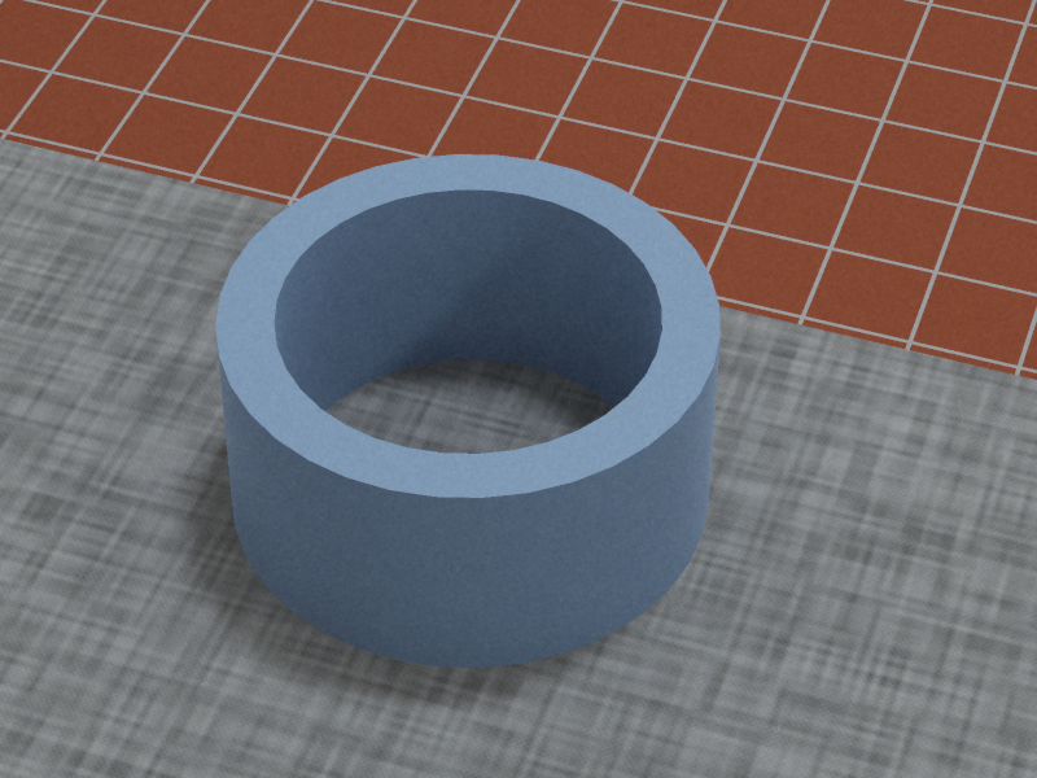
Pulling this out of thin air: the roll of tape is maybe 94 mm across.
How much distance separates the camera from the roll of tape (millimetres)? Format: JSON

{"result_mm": 543}

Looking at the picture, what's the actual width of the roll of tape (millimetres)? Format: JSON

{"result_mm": 95}

